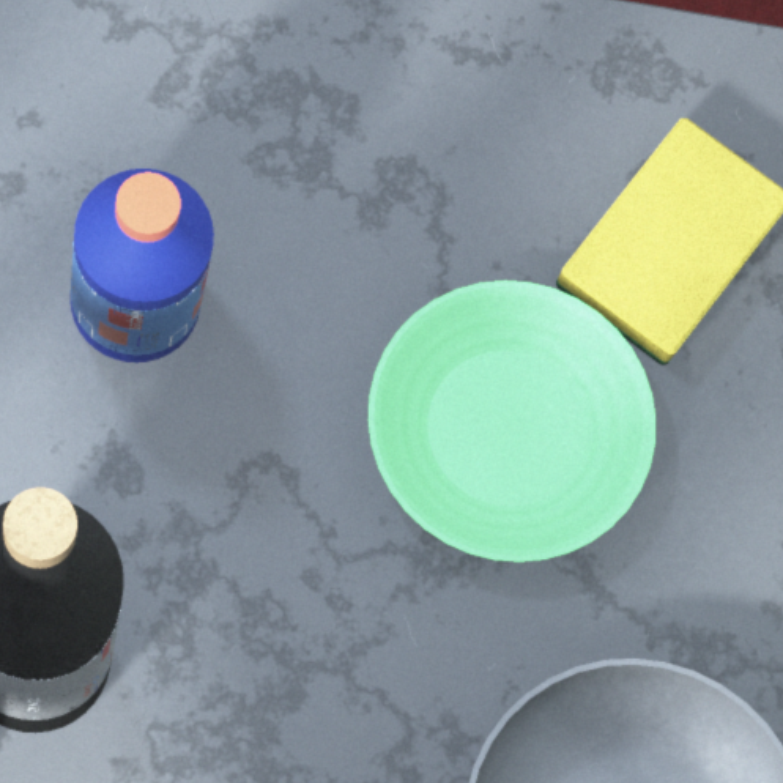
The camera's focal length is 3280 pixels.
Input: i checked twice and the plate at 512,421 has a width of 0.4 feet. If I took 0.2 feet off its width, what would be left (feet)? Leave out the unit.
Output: 0.2
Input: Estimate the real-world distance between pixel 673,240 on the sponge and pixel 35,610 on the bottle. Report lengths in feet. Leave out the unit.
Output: 1.2
